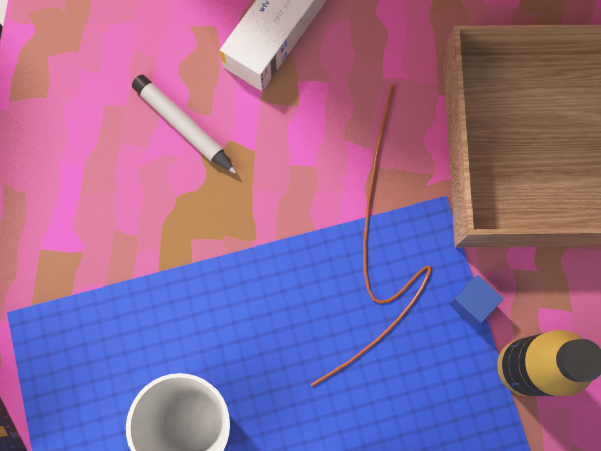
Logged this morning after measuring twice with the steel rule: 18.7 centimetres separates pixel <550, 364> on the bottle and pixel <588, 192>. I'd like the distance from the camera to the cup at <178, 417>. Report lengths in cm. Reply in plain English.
It's 55.4 cm away.
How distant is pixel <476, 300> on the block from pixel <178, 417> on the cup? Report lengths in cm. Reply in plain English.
I get 24.2 cm.
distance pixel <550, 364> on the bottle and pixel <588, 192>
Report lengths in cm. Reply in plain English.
That's given as 18.7 cm.
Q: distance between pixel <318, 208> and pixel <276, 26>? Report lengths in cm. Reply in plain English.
15.3 cm
